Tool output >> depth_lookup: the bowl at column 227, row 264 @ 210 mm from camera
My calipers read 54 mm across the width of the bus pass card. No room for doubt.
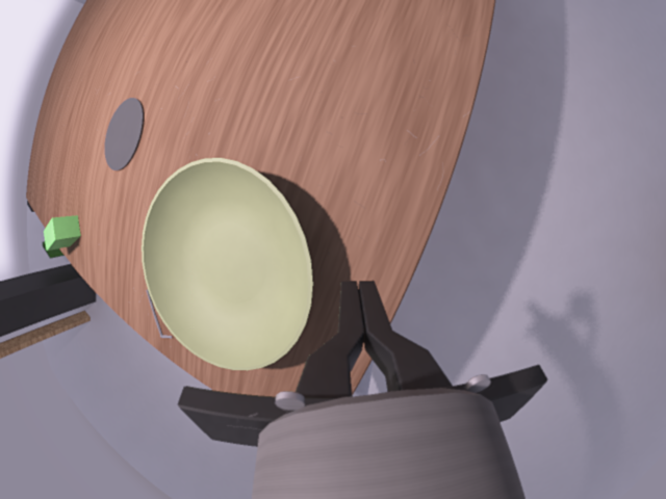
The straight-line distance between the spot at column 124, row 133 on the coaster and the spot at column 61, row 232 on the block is 195 mm.
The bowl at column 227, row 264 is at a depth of 210 mm.
